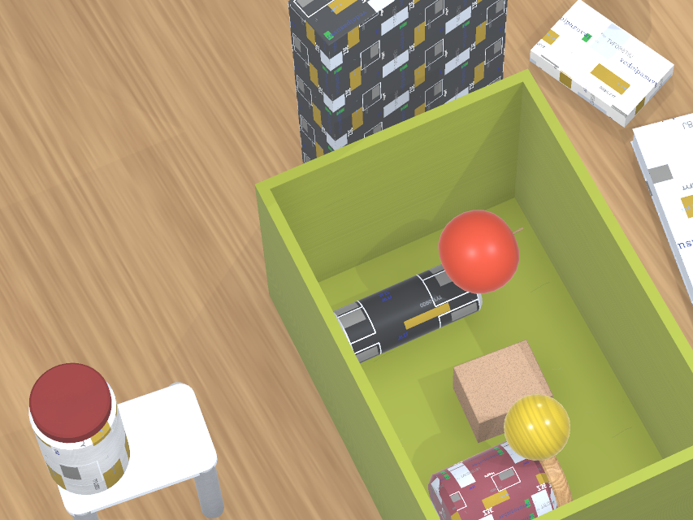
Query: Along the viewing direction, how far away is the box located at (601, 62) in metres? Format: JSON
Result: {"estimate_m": 2.35}
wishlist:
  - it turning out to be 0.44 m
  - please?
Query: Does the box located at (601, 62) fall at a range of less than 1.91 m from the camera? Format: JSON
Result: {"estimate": false}
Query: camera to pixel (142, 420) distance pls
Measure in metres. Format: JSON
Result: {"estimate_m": 2.1}
